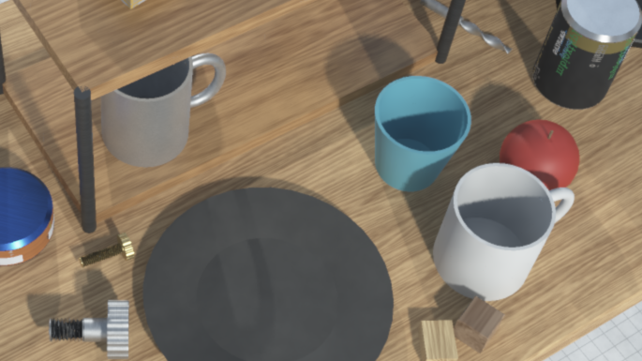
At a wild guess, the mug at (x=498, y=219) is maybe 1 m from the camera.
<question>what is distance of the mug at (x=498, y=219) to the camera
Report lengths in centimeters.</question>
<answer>118.6</answer>
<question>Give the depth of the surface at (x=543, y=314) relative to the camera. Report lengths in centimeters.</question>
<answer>114.7</answer>
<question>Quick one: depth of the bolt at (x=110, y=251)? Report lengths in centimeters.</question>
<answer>110.9</answer>
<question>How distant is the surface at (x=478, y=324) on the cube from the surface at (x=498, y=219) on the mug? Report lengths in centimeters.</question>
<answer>12.4</answer>
